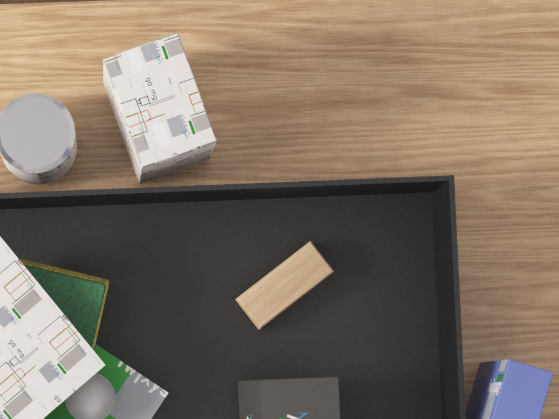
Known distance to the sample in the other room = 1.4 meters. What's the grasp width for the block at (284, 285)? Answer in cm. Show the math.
Depth ~ 225.1 cm
Endpoints: (272, 270), (296, 300)
Size in pixels = sqrt((296 - 272)**2 + (300 - 270)**2) = 38 px
Focal length ~ 2620 px
Real size = depth * size in pixels / focal length = 225.1 * 38 / 2620 = 3.3 cm
